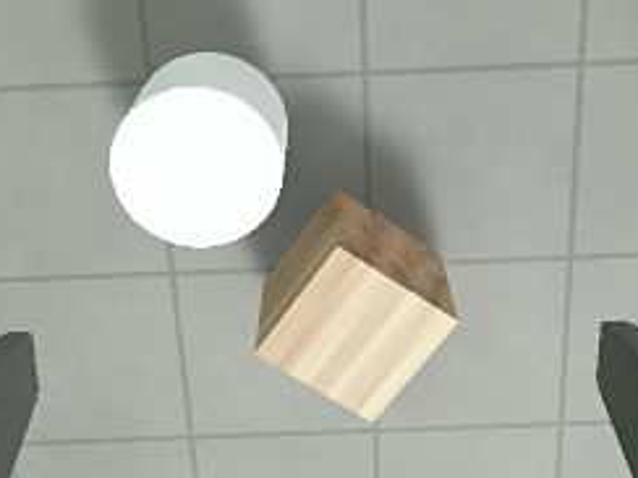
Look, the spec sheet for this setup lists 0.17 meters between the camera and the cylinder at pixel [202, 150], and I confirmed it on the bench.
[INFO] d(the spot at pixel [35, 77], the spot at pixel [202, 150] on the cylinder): 0.04 meters
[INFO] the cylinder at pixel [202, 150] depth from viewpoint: 0.17 meters
